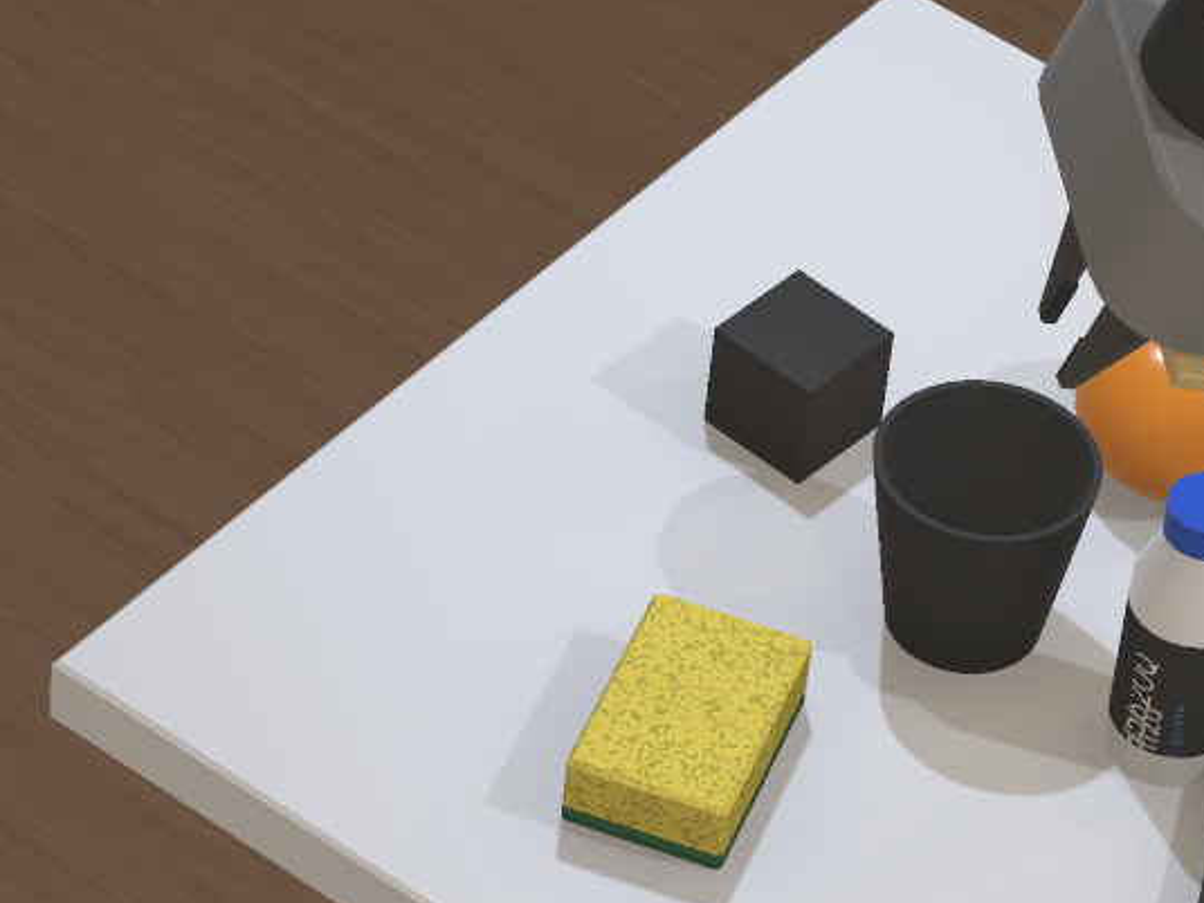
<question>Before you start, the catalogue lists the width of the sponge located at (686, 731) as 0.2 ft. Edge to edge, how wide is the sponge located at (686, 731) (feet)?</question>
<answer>0.2</answer>
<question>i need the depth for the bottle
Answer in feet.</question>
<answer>7.2</answer>
